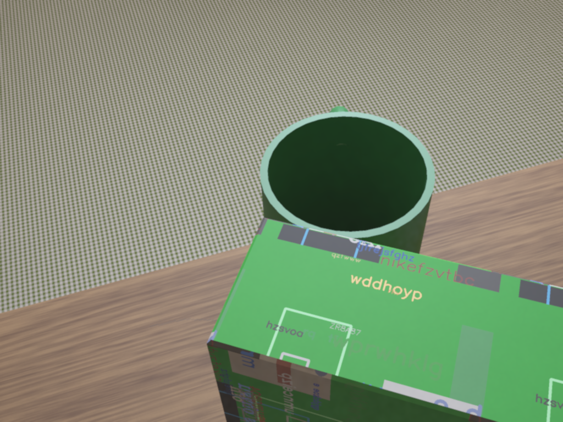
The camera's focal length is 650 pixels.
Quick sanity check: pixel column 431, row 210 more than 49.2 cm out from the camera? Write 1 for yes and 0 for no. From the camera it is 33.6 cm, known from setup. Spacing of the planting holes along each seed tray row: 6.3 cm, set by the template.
0
